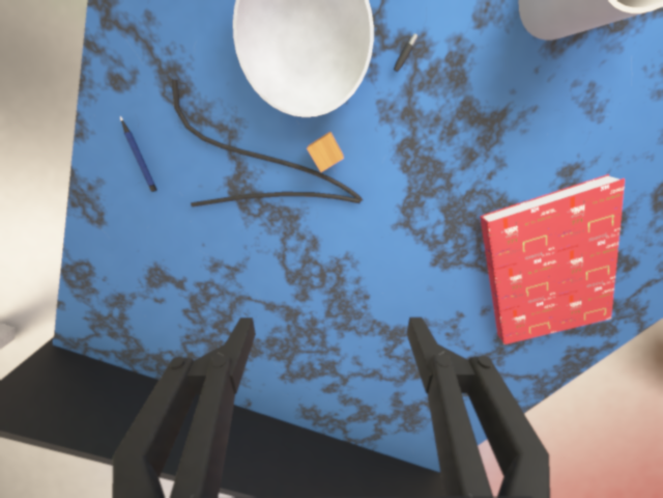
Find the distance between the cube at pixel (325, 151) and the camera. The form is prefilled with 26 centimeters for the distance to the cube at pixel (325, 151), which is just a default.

About 33 centimeters from the camera.

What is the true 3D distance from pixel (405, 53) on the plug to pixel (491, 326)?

It's about 45 centimeters.

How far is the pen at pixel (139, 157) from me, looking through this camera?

About 36 centimeters from the camera.

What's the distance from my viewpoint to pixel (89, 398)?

About 49 centimeters.

